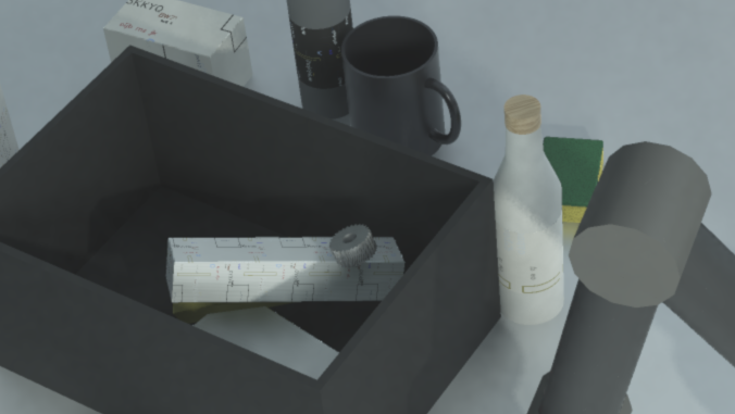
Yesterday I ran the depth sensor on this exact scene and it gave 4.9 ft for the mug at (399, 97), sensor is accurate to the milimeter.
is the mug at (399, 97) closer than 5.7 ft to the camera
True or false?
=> true
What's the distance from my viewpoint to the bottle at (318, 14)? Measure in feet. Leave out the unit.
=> 5
